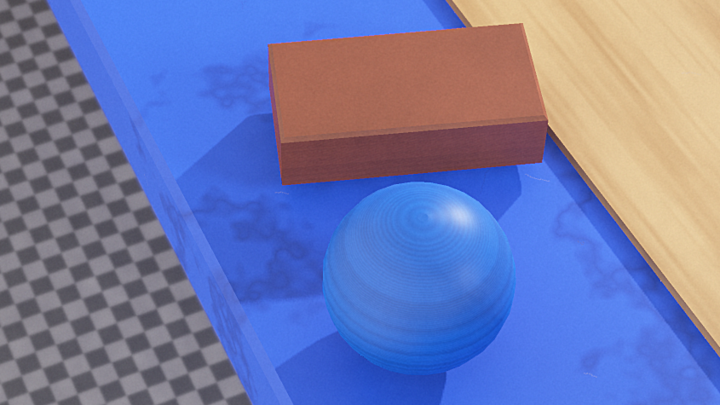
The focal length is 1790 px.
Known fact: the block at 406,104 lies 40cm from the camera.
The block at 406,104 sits 40cm from the camera.
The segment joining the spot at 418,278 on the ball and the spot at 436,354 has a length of 1.7cm.
